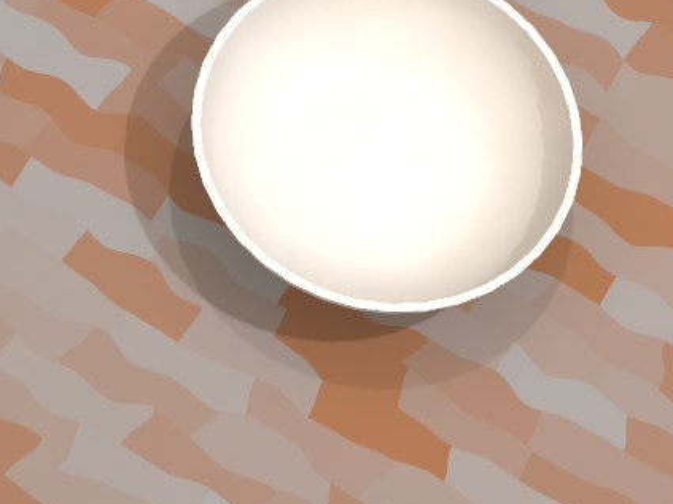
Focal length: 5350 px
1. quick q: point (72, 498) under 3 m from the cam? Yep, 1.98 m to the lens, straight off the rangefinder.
Yes
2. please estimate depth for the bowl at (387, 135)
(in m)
2.06 m
